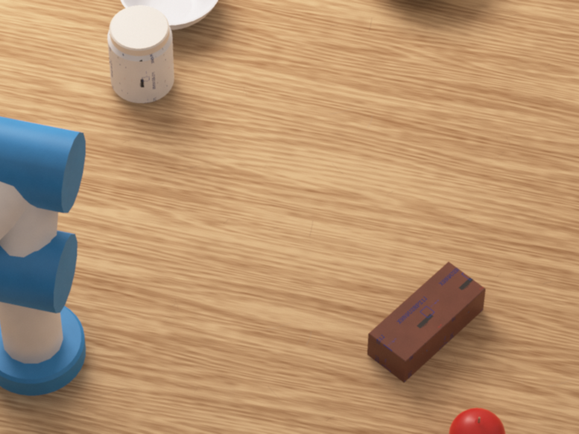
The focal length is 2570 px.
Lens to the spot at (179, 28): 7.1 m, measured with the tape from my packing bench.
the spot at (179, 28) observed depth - 7.1 m
